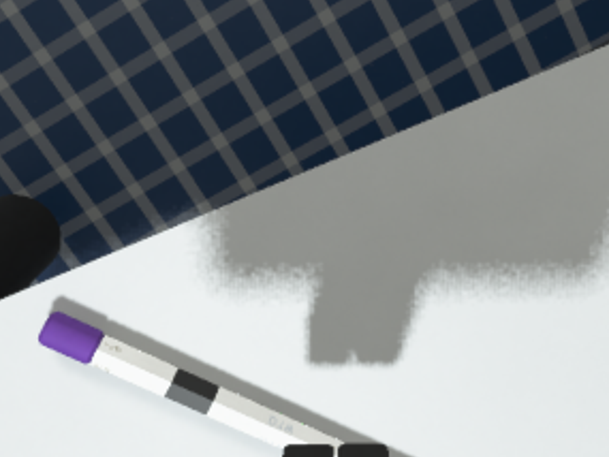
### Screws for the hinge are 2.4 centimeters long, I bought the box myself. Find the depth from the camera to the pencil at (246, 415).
about 18.1 centimeters

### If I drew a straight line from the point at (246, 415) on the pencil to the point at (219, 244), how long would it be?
about 4.2 centimeters

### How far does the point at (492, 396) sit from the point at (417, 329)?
about 2.7 centimeters

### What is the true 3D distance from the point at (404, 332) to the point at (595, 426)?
about 5.6 centimeters

